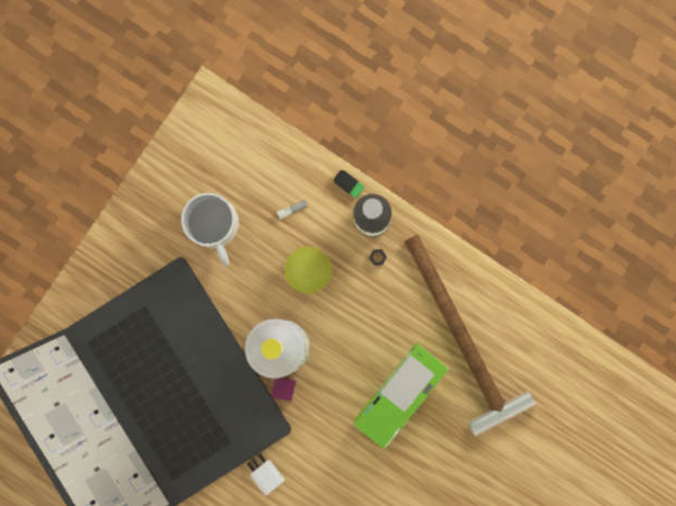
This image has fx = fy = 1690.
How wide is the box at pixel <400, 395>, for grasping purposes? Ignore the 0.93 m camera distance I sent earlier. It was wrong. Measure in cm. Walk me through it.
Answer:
Distance ≈ 253.8 cm
Endpoints: (383, 382), (416, 408)
Size in the image = √((416 − 383)² + (408 − 382)²) = 42 px
Actual size = distance × size in the image / focal length = 253.8 × 42 / 1690 = 6.3 cm
